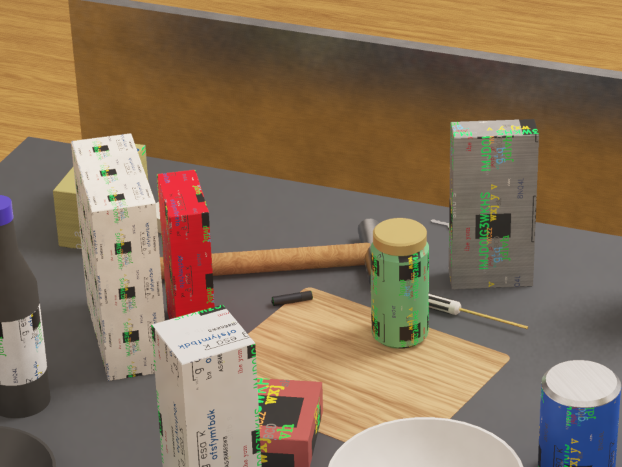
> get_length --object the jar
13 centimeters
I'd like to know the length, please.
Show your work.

True size = 13.0 cm (from the question)
No estimate is needed, so the answer is 13.0 cm.
